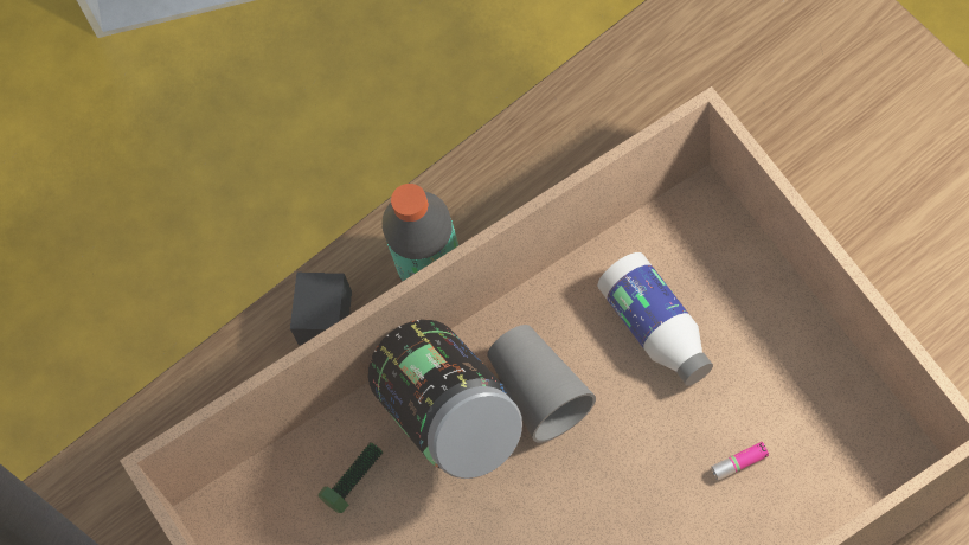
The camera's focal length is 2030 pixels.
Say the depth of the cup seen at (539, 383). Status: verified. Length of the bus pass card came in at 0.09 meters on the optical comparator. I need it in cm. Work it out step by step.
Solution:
Physical size ≈ 10.2 cm
Opposite edges: (497, 340), (571, 426)
Size in the image = √((571 − 497)² + (426 − 340)²) = 113 px
Distance = focal length × physical size ÷ size in the image = 2030 × 10.2 ÷ 113 = 183.2 cm
